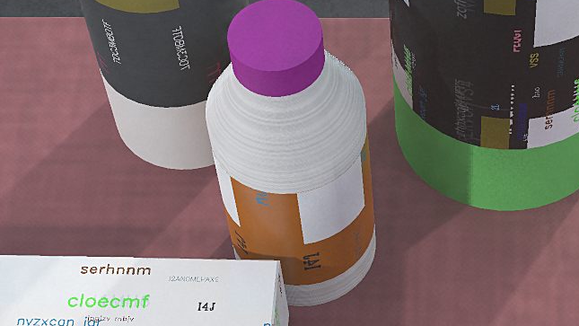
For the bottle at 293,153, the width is 5 cm.
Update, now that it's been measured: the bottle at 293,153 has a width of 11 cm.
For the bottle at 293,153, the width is 11 cm.
